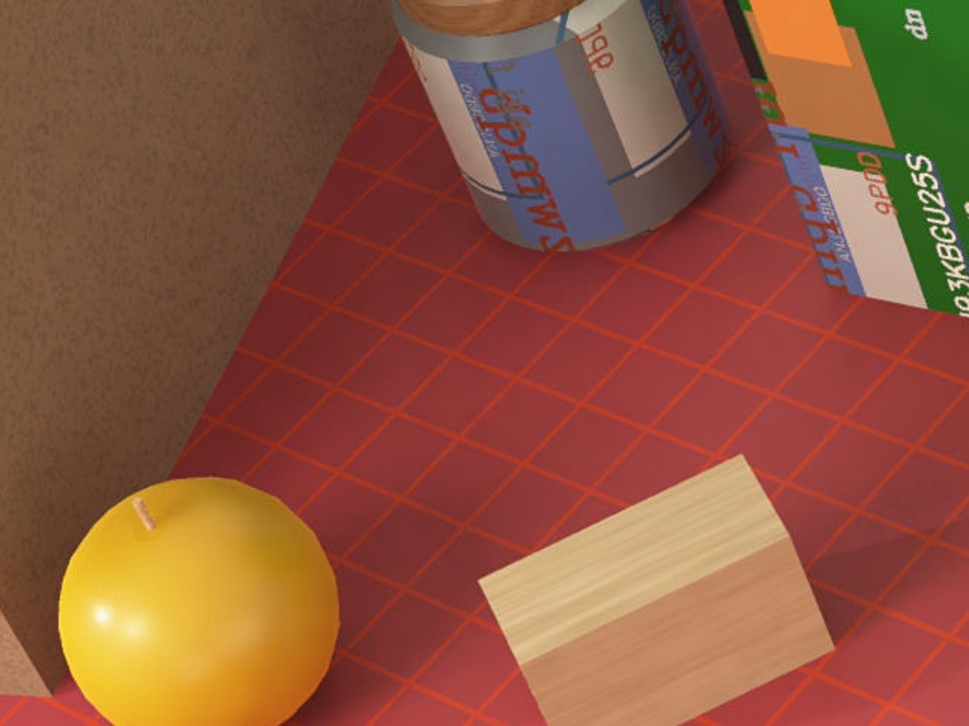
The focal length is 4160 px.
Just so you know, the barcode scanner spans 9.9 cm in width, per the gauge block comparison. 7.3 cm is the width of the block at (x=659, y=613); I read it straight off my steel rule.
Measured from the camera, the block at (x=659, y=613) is 101.9 cm away.
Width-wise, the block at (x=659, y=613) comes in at 7.3 cm.
